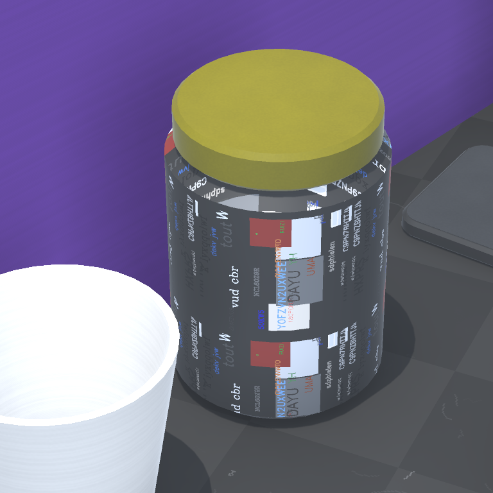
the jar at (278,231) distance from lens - 0.587 m
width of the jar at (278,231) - 0.078 m
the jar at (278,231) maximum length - 0.134 m
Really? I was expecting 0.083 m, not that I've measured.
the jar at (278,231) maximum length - 0.134 m
